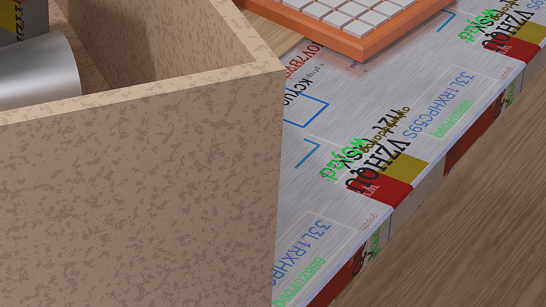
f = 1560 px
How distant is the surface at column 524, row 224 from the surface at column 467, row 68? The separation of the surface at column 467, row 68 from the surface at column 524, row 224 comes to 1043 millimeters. 1043 millimeters
